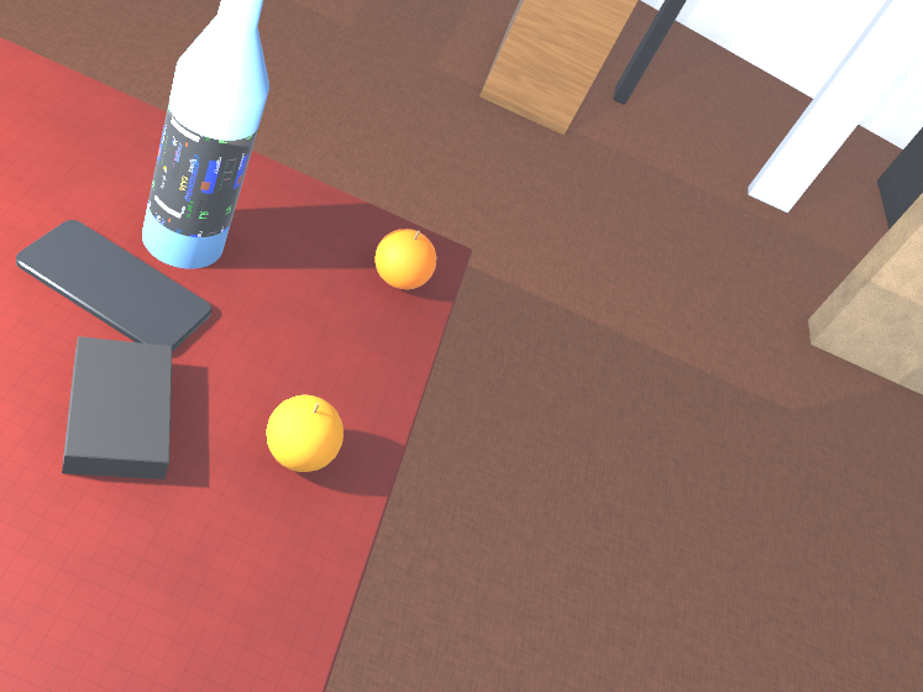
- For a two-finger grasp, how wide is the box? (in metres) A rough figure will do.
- 0.07 m
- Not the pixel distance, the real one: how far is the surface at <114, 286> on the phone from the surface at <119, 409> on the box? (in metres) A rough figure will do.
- 0.14 m
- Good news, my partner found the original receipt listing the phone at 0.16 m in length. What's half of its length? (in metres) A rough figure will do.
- 0.08 m
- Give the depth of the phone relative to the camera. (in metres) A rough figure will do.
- 0.84 m
